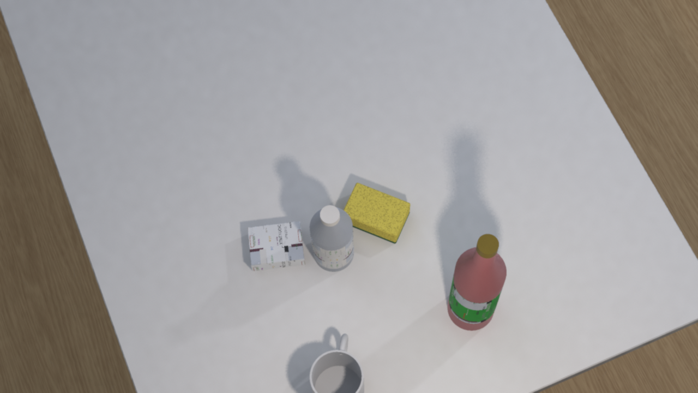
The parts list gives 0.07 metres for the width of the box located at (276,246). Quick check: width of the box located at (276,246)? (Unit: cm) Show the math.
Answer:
Real size ≈ 7.0 cm (as stated)
There's nothing to calculate: the width is 7.0 cm.
